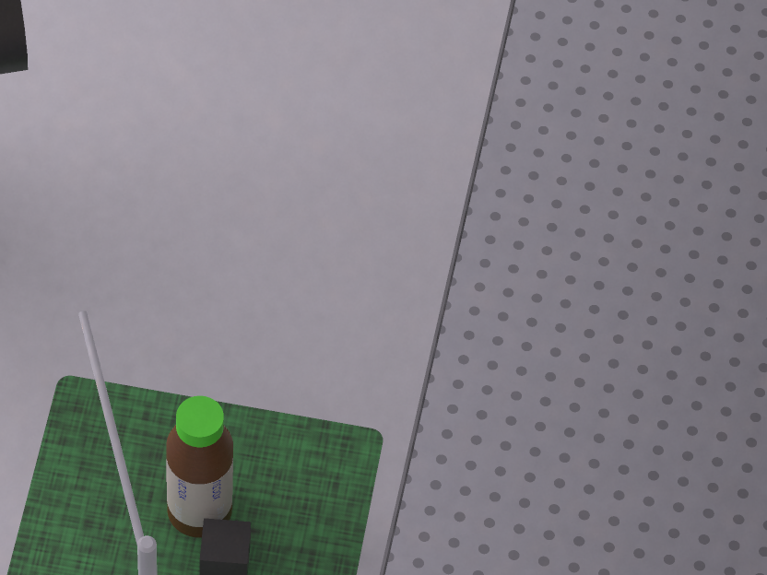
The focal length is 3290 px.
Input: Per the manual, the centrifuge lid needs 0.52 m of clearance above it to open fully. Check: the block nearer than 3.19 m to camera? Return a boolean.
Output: true
